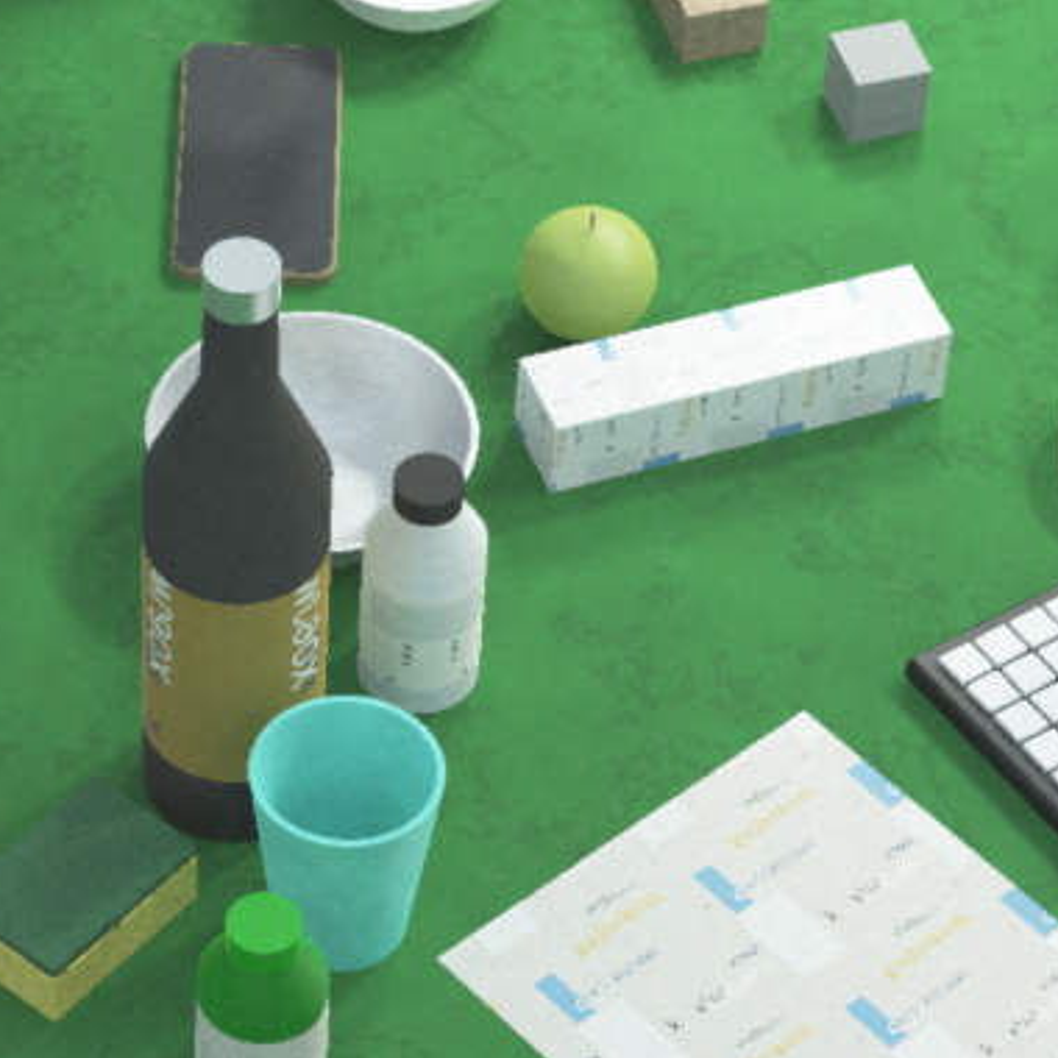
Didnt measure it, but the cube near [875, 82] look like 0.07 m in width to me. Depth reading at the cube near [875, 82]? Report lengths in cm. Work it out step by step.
Actual size ≈ 5.4 cm
Endpoints: (822, 92), (931, 70)
Size in pixels = √((931 - 822)² + (92 - 70)²) = 111 px
Focal length ≈ 5060 px
Distance = focal length · actual size / size in pixels = 5060 · 5.4 / 111 = 246.2 cm
